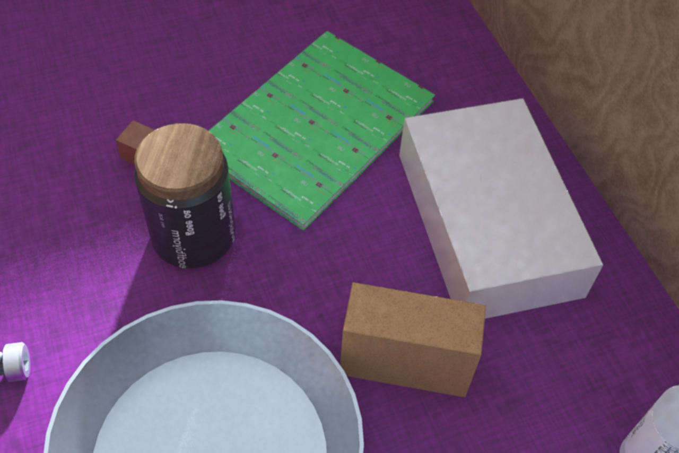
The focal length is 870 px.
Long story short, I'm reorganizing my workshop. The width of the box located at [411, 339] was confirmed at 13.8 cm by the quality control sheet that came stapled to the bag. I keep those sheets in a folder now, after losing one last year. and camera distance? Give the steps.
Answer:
Actual size: about 13.8 cm (from the question)
Opposite edges: (343, 328), (481, 352)
Size in the image = sqrt((481 - 343)^2 + (352 - 328)^2) = 140 px
Distance from the camera = focal length * actual size / size in the image = 870 * 13.8 / 140 = 85.8 cm
